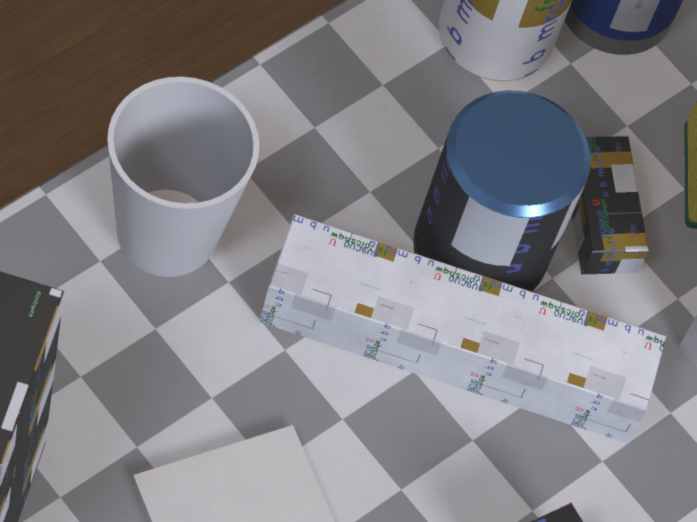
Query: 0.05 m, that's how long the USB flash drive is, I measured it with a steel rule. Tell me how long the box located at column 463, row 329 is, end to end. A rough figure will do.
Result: 0.2 m
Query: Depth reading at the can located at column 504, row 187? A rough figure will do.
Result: 1.4 m
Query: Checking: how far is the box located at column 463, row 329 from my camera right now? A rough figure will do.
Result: 1.5 m
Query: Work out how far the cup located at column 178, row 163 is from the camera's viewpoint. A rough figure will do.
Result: 1.5 m
